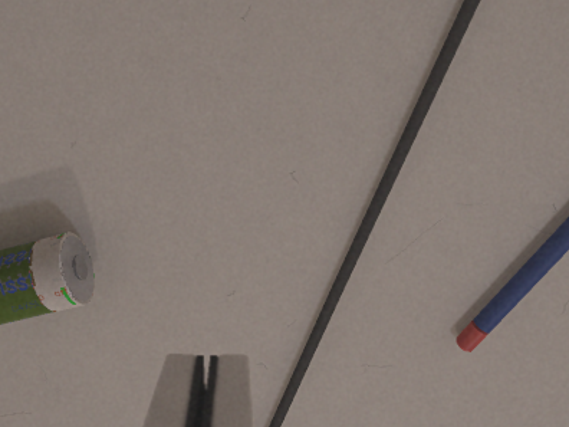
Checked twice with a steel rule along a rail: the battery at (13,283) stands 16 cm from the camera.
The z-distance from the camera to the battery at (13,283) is 16 cm.
